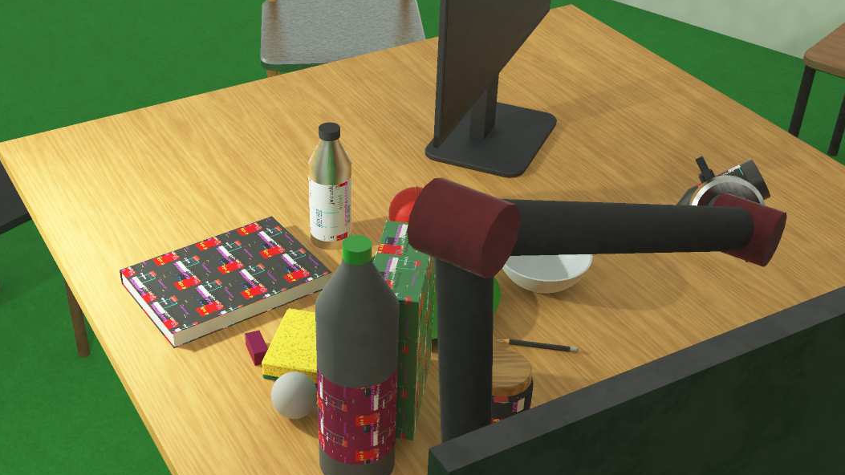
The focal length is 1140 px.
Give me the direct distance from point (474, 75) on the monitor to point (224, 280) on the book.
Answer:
roughly 50 cm
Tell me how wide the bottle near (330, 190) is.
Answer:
roughly 6 cm
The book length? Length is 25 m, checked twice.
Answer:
About 25 cm, going by the photo. Is 25 m a typo?
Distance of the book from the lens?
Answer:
roughly 157 cm
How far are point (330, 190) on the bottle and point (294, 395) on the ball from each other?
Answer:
roughly 37 cm
